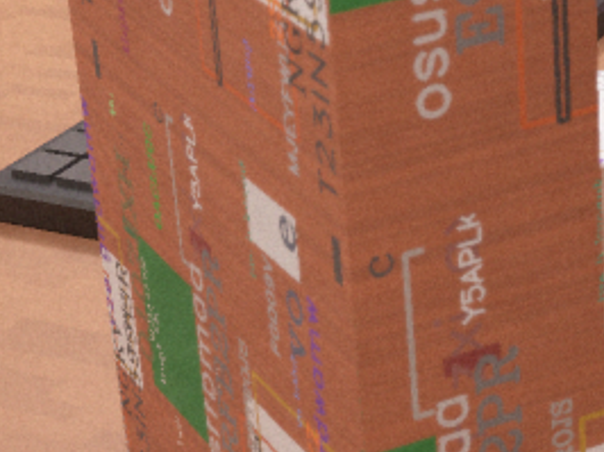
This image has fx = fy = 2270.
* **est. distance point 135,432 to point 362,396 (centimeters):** 16.8
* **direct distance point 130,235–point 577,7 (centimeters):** 16.4
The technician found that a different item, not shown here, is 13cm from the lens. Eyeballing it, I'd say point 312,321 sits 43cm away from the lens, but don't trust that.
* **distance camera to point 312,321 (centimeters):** 45.6
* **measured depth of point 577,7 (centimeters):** 43.1
